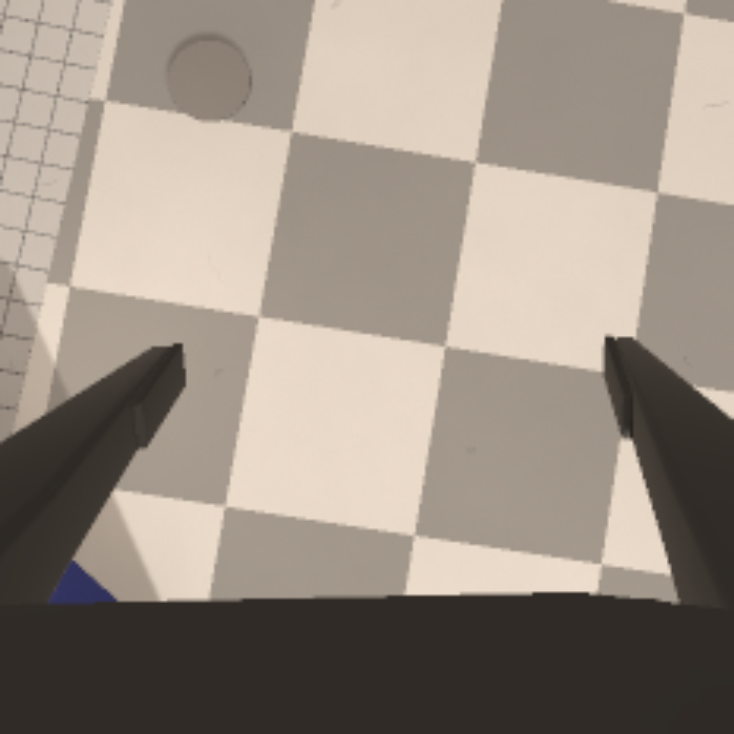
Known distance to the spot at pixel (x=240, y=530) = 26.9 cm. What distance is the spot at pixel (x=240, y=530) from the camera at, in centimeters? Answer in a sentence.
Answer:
You said it's 26.9 cm.
